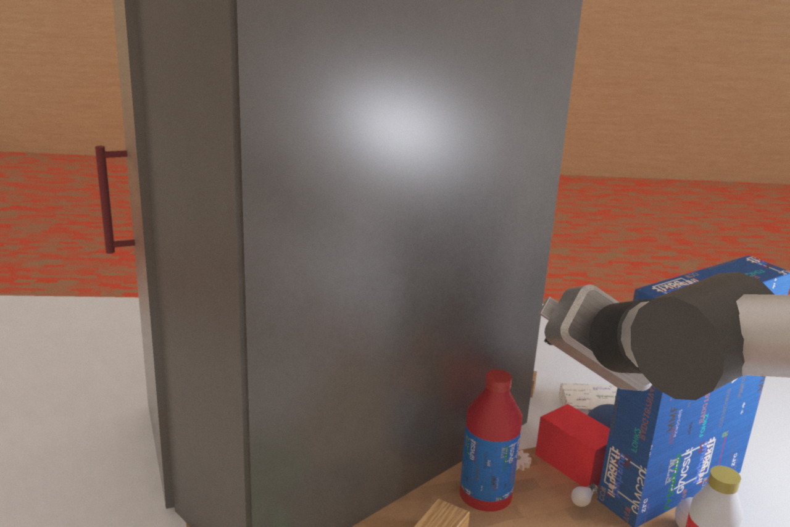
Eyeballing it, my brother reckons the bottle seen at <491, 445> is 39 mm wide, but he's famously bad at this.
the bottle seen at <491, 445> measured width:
63 mm.
